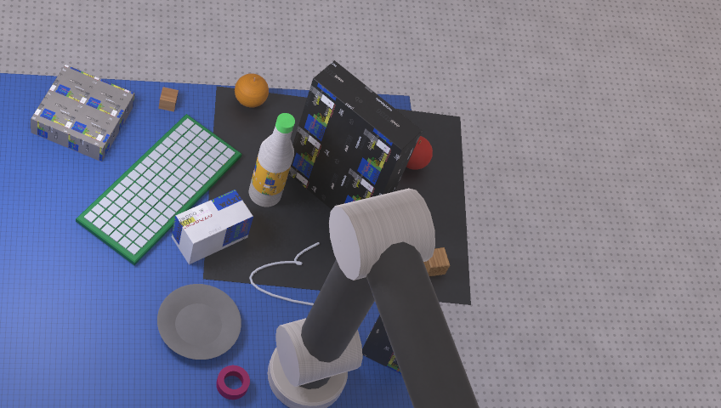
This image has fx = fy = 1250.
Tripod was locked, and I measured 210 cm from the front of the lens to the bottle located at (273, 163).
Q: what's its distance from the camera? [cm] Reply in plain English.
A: The stated value is 210 cm.
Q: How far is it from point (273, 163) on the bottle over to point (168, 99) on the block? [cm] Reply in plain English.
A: I get 28 cm.
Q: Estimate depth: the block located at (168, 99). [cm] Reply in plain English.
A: Depth: 226 cm.
